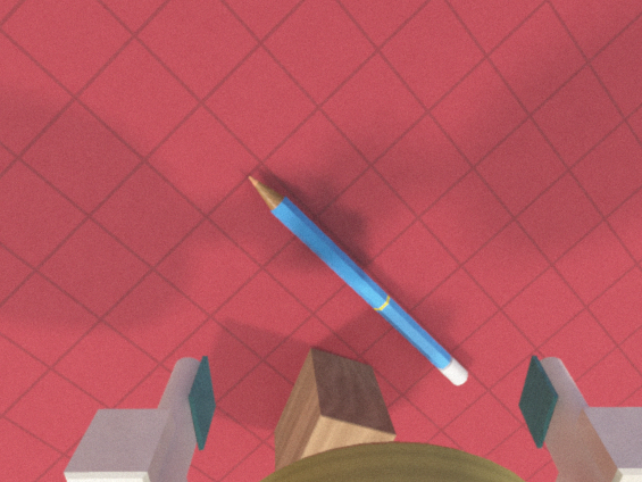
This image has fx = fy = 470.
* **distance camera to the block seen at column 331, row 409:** 181mm.
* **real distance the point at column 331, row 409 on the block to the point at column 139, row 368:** 93mm.
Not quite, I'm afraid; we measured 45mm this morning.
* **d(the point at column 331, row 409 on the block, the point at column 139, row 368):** 45mm.
